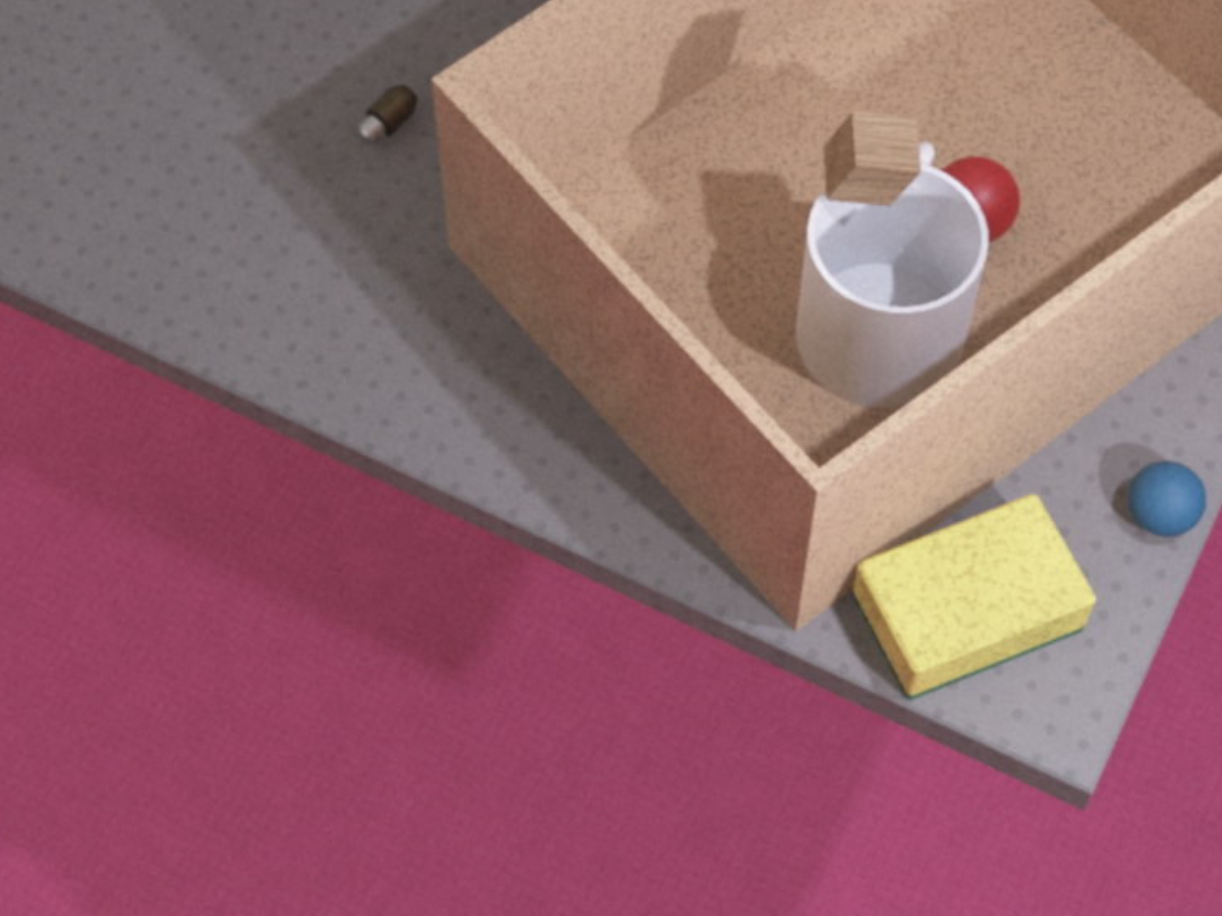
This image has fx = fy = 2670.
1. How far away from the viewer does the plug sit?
155 cm.
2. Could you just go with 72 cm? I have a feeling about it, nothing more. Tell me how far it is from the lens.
155 cm.
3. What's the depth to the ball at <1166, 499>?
137 cm.
